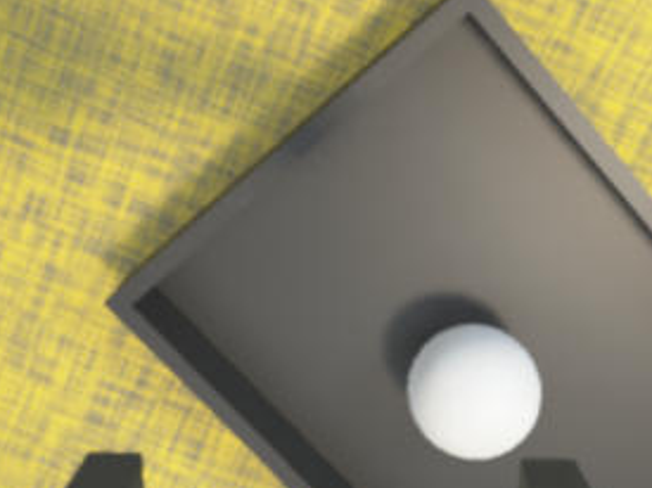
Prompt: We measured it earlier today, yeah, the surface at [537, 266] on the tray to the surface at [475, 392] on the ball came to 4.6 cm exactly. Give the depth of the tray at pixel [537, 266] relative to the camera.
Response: 25.3 cm

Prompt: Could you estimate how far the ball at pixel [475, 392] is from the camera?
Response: 22.8 cm

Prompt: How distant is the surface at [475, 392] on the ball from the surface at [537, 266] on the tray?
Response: 4.6 cm

